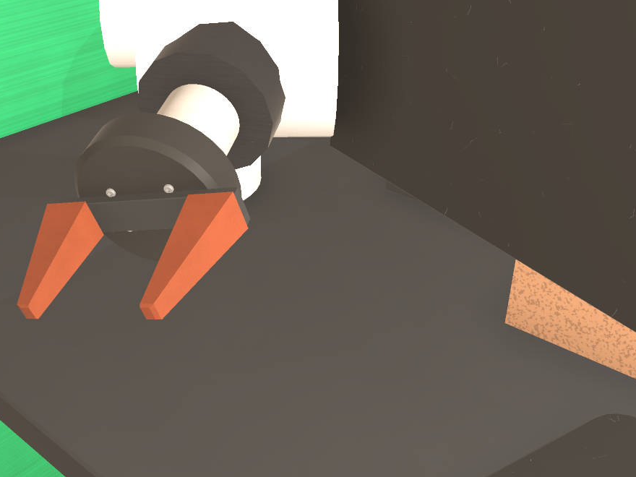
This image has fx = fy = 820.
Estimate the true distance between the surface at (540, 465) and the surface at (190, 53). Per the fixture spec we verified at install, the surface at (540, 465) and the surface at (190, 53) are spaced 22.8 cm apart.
22.8 cm
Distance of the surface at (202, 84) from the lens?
About 33.8 cm
